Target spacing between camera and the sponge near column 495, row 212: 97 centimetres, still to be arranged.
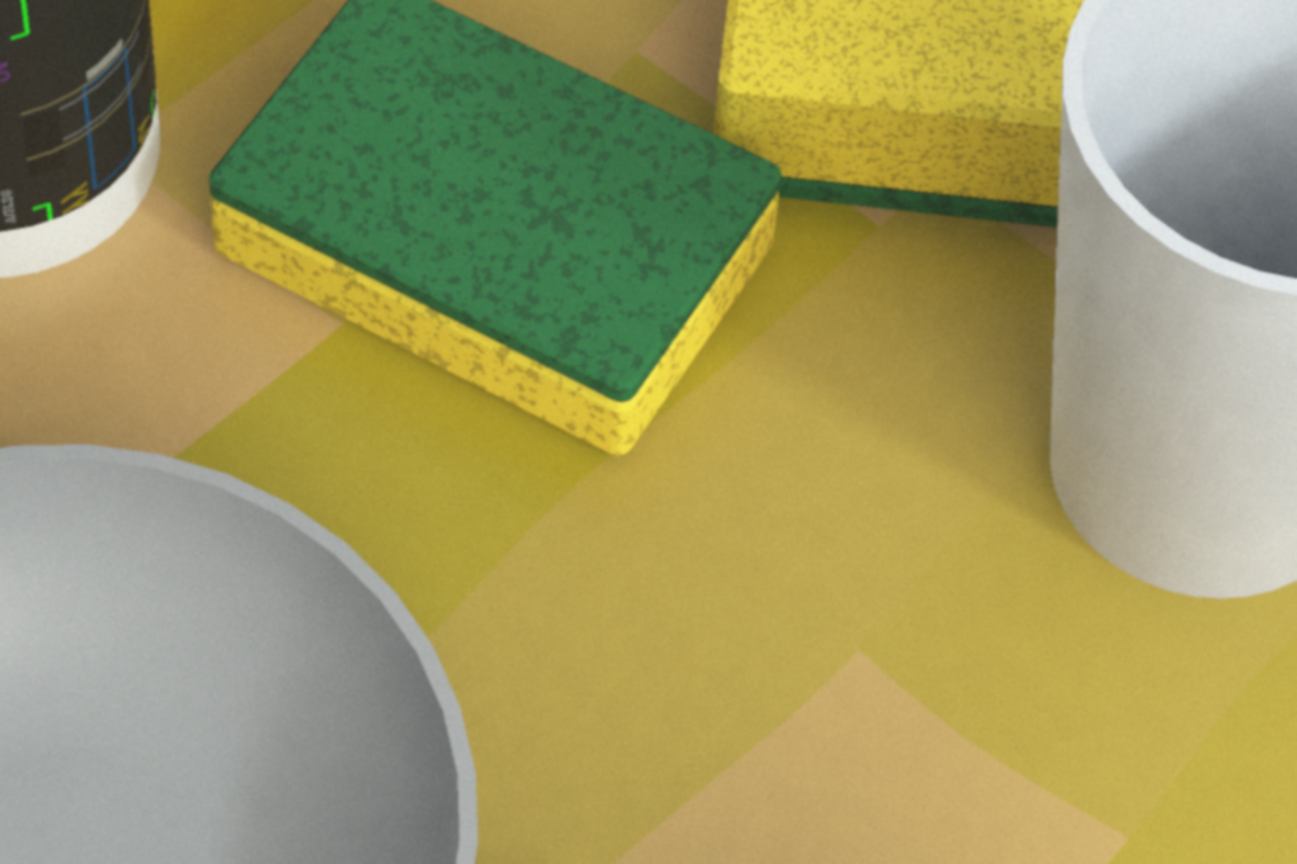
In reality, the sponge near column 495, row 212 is 6 centimetres wide.
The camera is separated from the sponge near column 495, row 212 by 77 centimetres.
